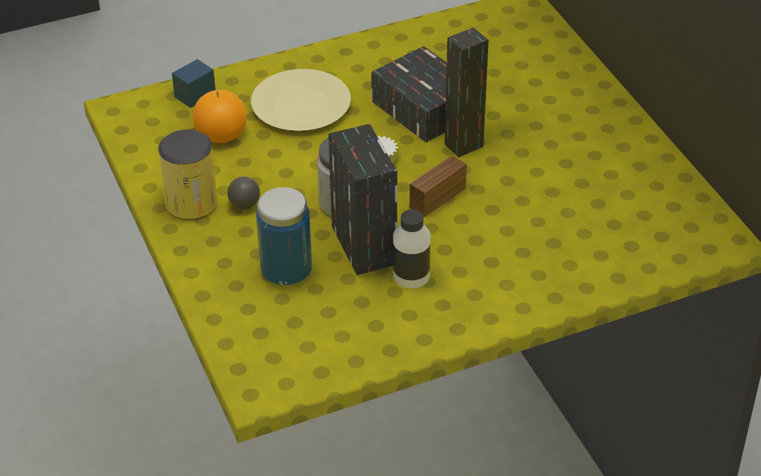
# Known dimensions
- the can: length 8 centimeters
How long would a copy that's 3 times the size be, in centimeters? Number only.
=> 24
